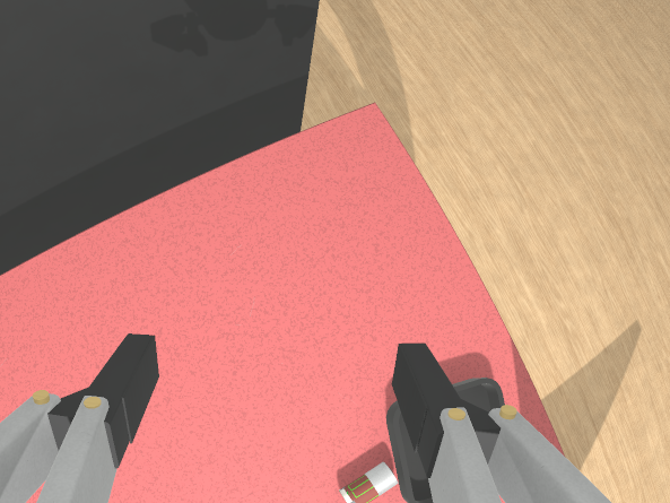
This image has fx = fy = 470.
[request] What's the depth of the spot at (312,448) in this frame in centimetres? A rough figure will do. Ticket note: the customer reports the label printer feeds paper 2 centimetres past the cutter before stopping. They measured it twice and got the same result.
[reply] That's 41 centimetres.
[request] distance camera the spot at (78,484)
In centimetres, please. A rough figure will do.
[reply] 8 centimetres from the camera.
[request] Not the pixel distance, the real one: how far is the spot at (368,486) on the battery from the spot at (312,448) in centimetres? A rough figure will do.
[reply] It's about 7 centimetres.
